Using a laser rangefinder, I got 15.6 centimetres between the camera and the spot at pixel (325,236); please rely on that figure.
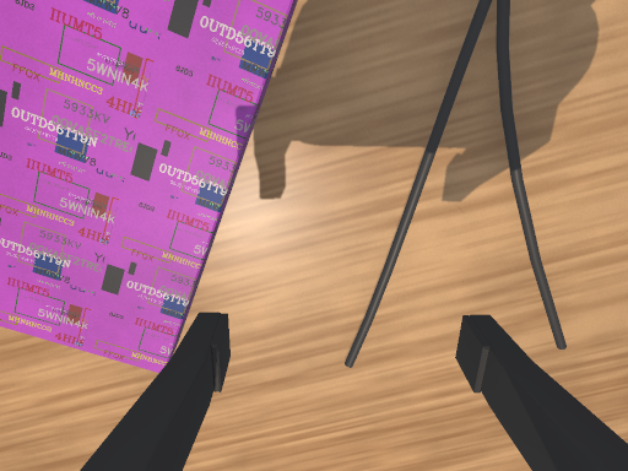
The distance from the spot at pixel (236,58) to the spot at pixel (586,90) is 11.5 centimetres.
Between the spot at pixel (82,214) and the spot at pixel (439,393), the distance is 16 centimetres.
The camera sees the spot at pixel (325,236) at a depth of 15.6 centimetres.
